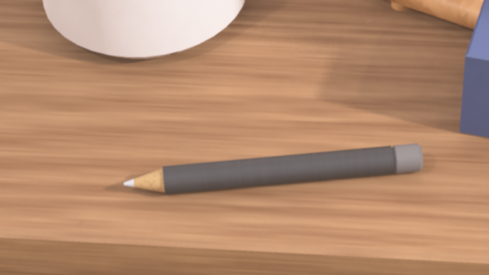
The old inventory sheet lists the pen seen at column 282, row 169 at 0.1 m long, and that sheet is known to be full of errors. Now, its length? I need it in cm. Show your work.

Depth: about 46.3 cm
Edges: (124, 183), (423, 156)
Apparent span = sqrt((423 - 124)^2 + (183 - 156)^2) = 300 px
Focal length: about 1500 px
Physical span = depth * apparent span / focal length = 46.3 * 300 / 1500 = 9.3 cm
